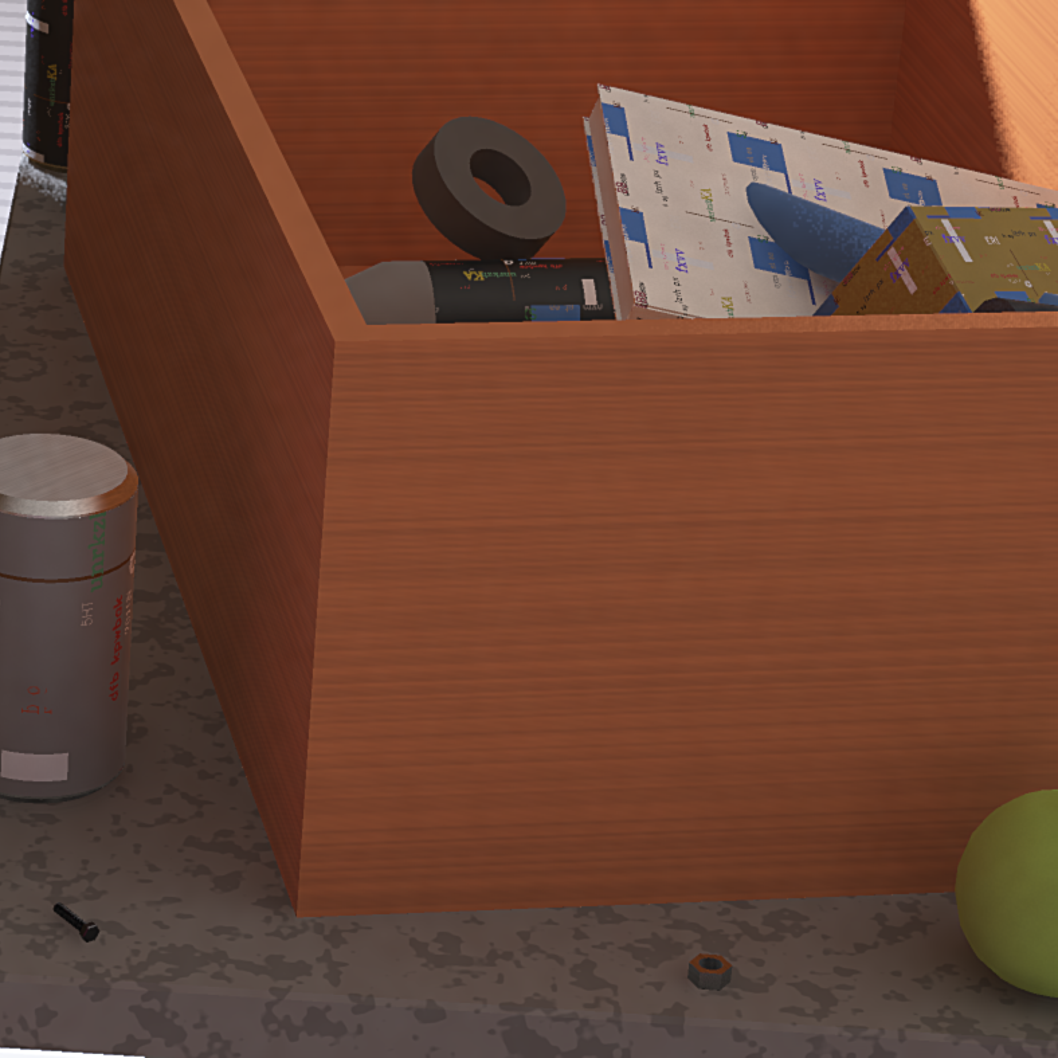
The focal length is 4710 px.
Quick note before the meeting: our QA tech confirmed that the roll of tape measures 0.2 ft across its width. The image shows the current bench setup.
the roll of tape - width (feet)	0.2
